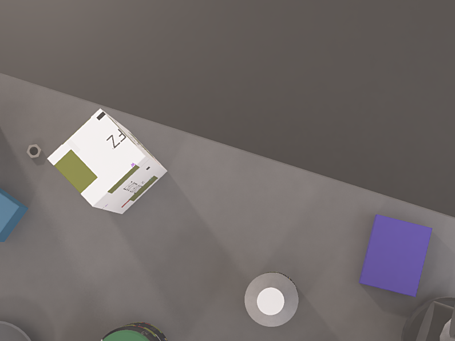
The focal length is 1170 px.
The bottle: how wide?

0.06m

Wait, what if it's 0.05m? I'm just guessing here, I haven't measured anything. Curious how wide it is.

0.06m

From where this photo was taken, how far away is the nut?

1.47m

